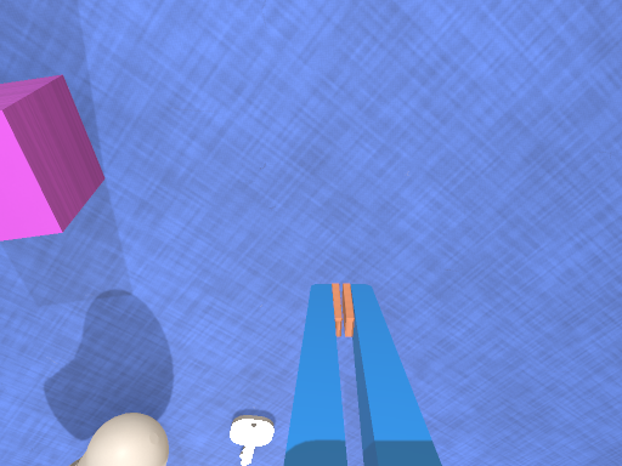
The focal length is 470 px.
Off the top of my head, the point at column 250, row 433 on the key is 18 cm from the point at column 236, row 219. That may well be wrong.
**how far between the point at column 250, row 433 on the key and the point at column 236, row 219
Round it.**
15 cm.

